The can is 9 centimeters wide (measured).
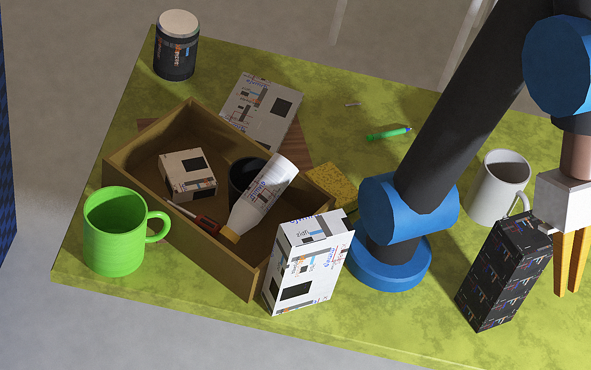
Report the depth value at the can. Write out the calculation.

True span = 9.0 cm (as stated)
Opposite edges: (154, 43), (197, 48)
Apparent span = sqrt((197 - 154)**2 + (48 - 43)**2) = 43 px
Focal length ~ 930 px
Distance = focal length * true span / apparent span = 930 * 9.0 / 43 = 194.7 cm
